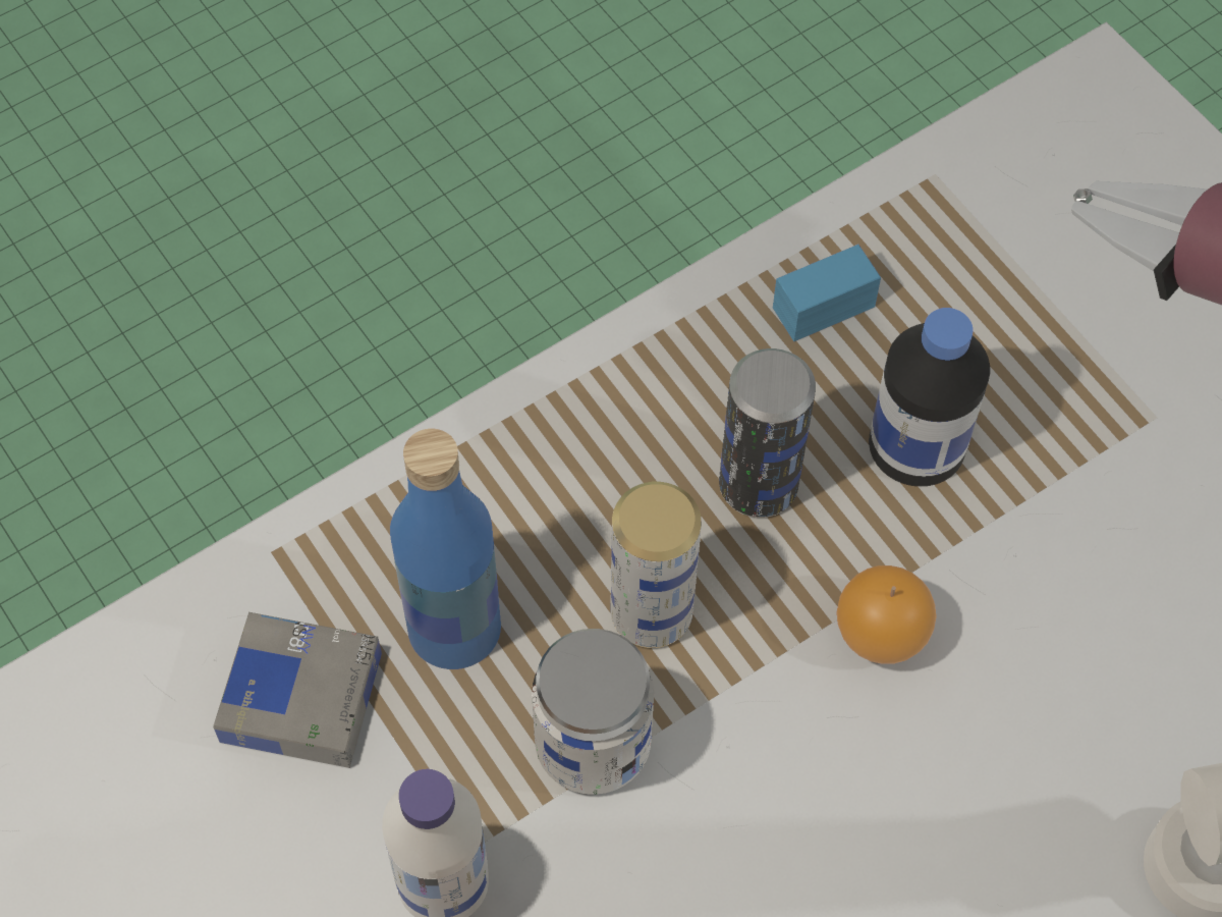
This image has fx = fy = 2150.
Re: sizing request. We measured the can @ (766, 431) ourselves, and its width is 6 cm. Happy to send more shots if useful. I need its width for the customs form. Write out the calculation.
Actual size ≈ 6.0 cm, as given
No estimate is needed, so the answer is 6.0 cm.
